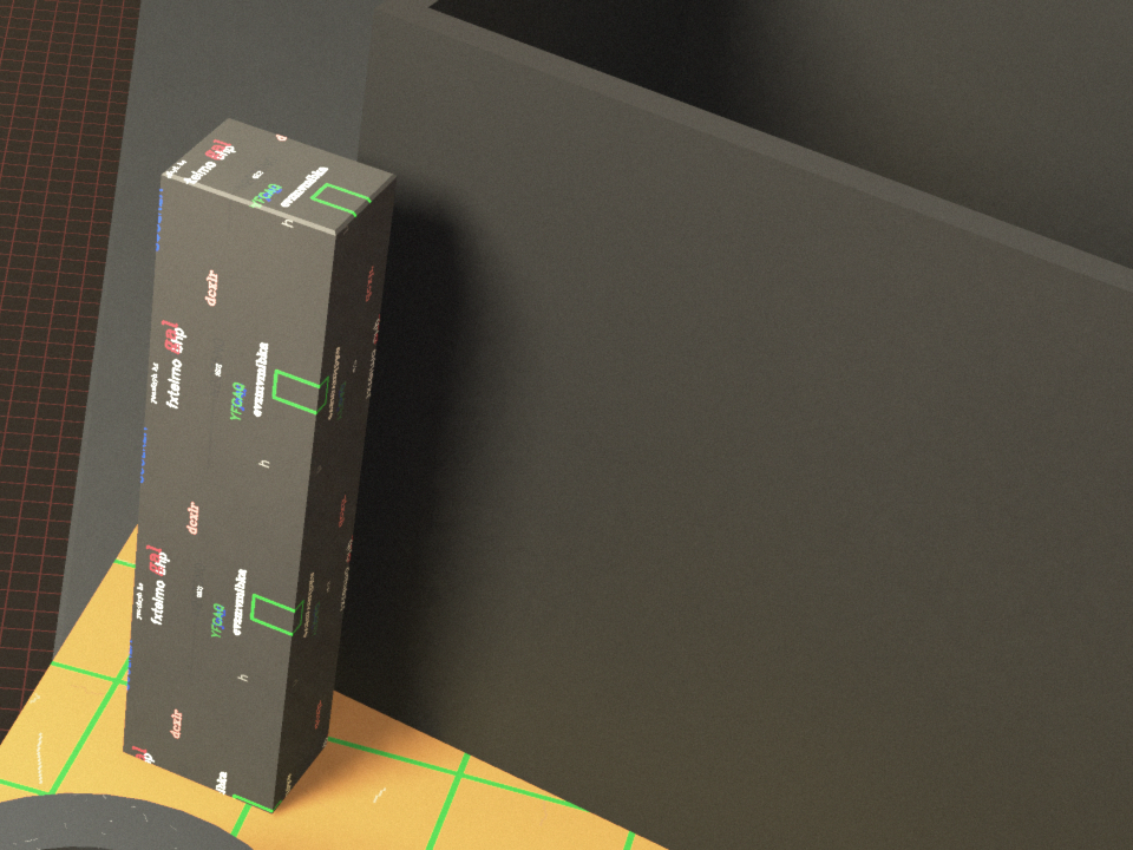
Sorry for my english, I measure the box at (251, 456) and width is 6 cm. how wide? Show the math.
Actual size = 6.0 cm (from the question)
Answer: 6.0 cm
